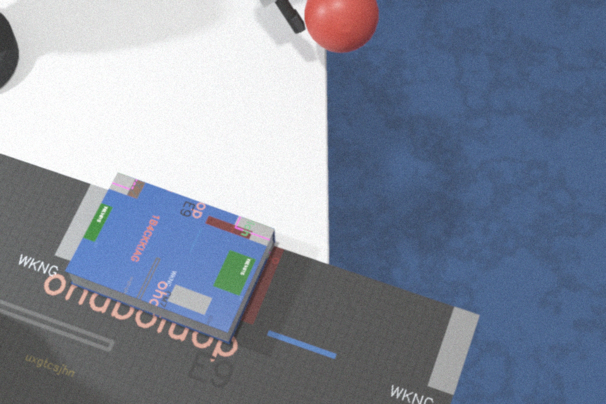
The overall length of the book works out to 0.176 m.
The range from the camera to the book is 1.185 m.
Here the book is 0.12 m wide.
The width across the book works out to 0.12 m.
